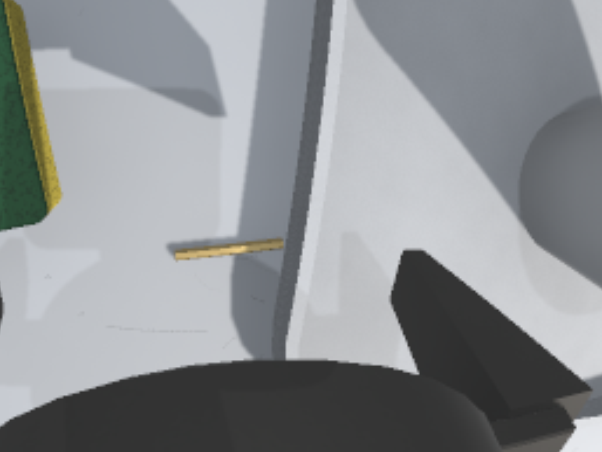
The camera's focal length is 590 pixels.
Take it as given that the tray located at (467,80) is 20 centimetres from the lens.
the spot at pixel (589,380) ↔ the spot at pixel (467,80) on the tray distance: 14.9 centimetres.
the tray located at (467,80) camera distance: 20 centimetres.
